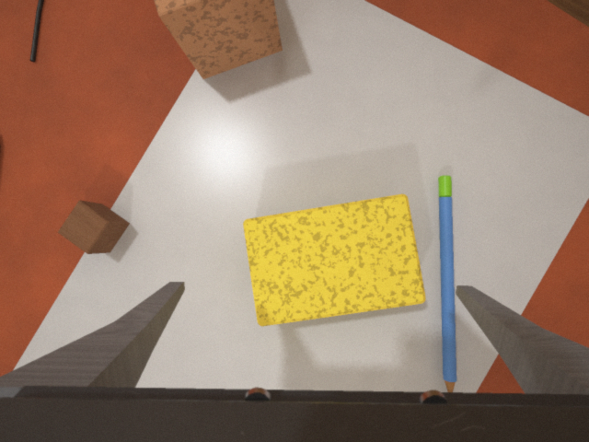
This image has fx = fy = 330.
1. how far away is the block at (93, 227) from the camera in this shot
219 millimeters
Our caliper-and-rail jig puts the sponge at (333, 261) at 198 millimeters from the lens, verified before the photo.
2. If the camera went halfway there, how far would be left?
99 millimeters
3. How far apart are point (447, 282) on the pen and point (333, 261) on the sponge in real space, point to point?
83 millimeters
